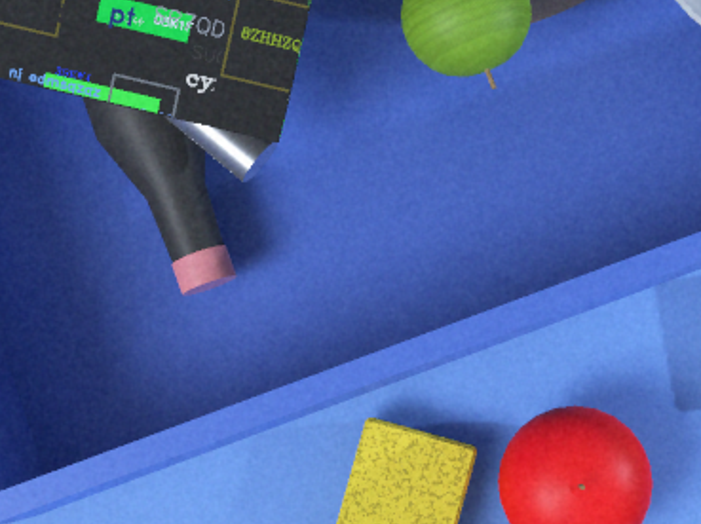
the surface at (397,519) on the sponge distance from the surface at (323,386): 4.7 inches
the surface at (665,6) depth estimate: 33.2 inches
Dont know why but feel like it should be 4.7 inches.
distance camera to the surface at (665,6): 33.2 inches
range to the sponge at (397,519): 31.6 inches
